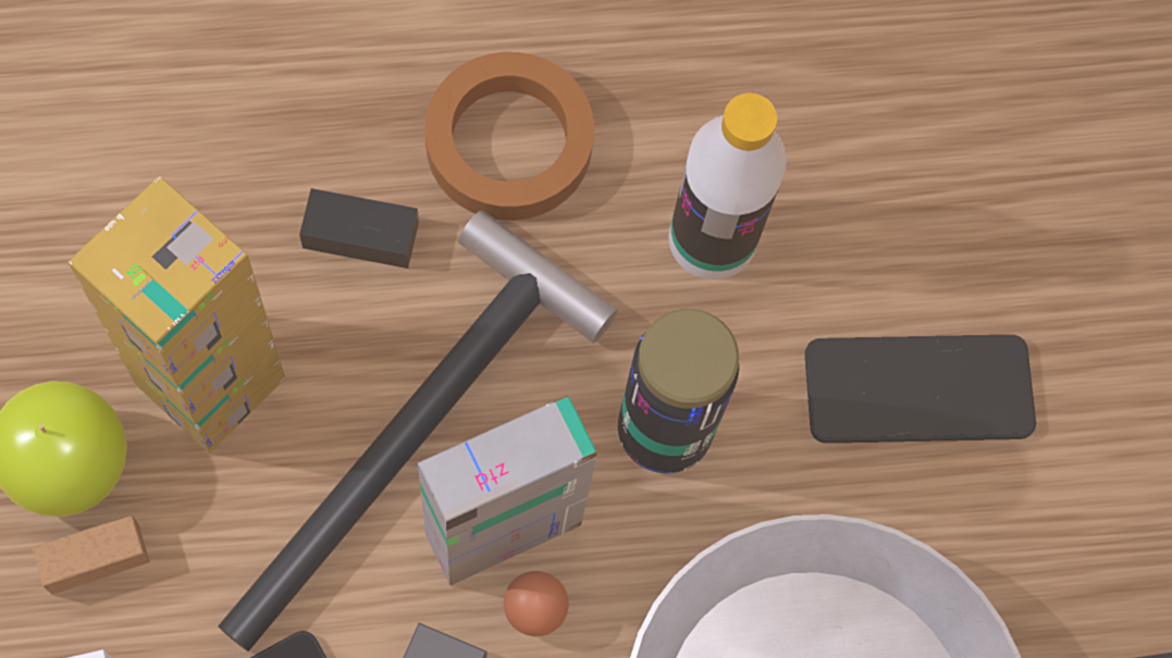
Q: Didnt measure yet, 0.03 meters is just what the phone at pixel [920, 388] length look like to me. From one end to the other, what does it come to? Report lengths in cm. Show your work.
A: Distance from the camera: about 123.5 cm
Edges: (807, 391), (1031, 386)
Apparent span = sqrt((1031 - 807)^2 + (391 - 386)^2) = 224 px
Focal length: about 1940 px
Physical span = distance from the camera * apparent span / focal length = 123.5 * 224 / 1940 = 14.3 cm
